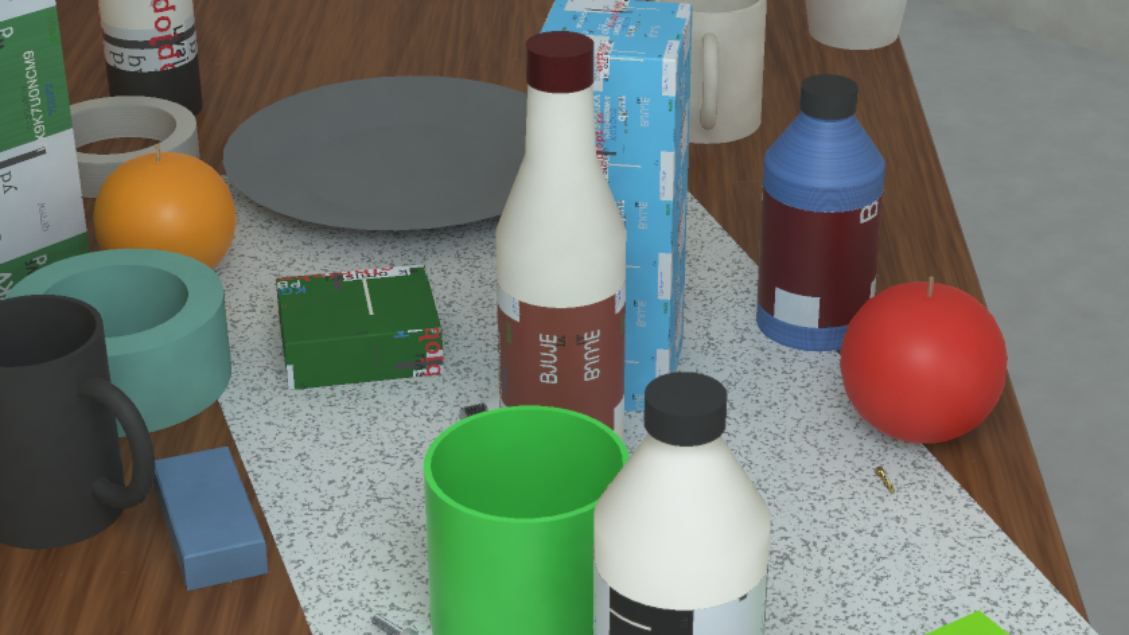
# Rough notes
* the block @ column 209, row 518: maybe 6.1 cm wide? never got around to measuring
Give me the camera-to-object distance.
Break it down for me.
Physical size ≈ 3.8 cm
Edges: (169, 530), (249, 504)
Size in pixels = √((249 − 169)² + (530 − 504)²) = 84 px
Focal length ≈ 2010 px
Depth = focal length × physical size ÷ size in pixels = 2010 × 3.8 ÷ 84 = 90.9 cm
